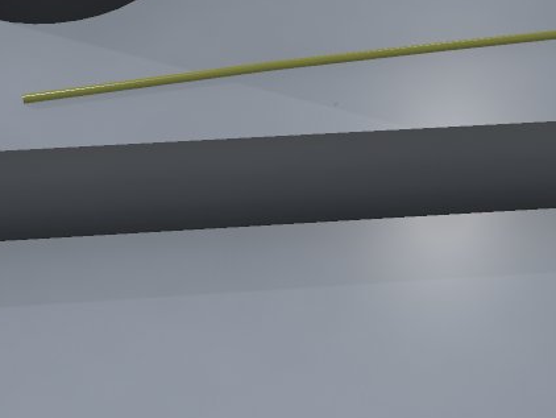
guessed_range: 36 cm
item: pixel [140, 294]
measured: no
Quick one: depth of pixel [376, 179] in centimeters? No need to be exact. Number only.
32
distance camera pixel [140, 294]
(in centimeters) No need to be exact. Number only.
31
